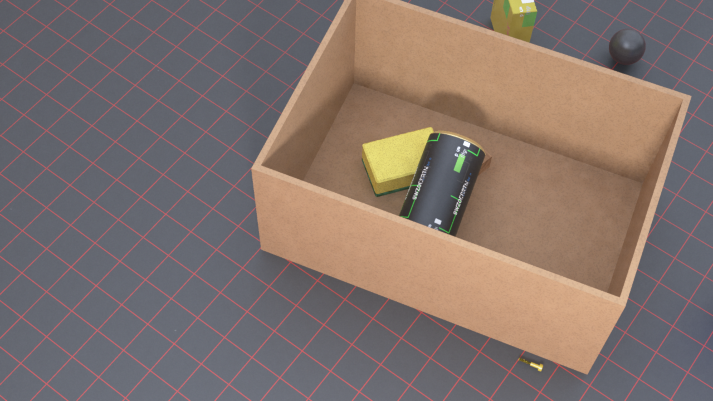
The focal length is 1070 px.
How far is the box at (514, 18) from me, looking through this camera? Approx. 1.273 m
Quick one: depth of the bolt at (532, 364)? Approx. 1.128 m
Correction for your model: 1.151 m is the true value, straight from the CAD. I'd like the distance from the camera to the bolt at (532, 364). 1.151 m
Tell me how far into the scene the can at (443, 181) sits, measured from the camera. Approx. 1.169 m
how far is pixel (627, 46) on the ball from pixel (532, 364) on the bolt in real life Approx. 0.436 m
